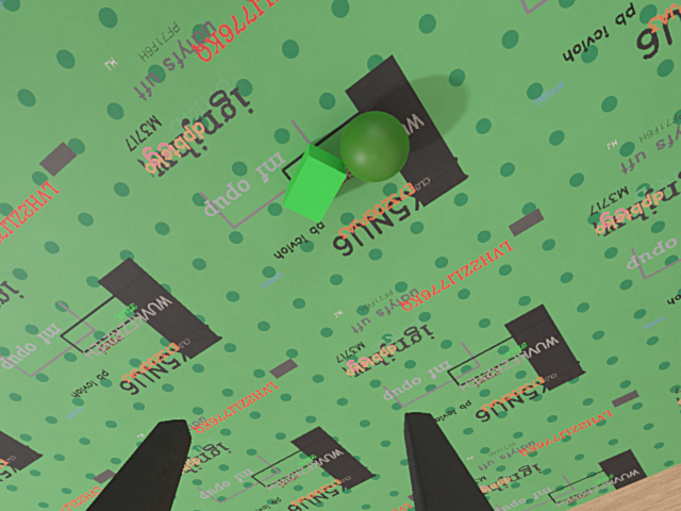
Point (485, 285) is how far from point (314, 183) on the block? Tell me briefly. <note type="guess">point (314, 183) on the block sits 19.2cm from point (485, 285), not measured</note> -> They're about 15.7cm apart.
